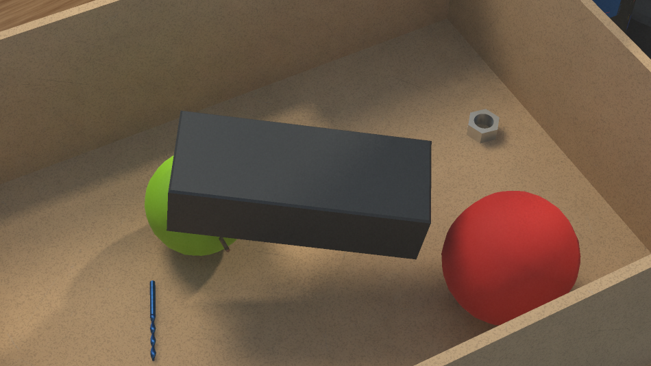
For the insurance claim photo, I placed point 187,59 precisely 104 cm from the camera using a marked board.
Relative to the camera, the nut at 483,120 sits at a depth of 109 cm.
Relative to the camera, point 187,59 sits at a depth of 104 cm.
